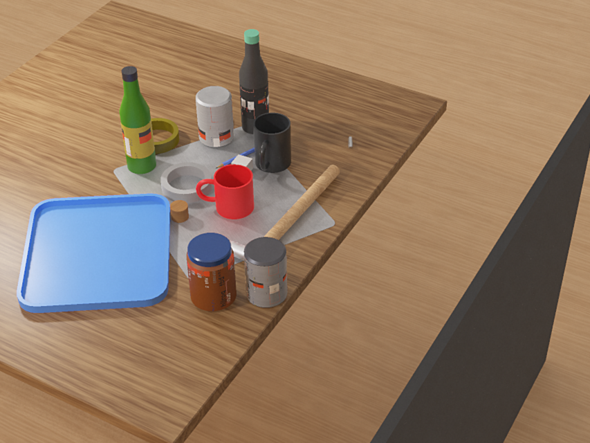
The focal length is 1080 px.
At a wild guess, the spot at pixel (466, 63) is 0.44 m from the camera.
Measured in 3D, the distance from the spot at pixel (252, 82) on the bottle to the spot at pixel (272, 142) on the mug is 0.15 m.
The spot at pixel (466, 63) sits 3.77 m from the camera.
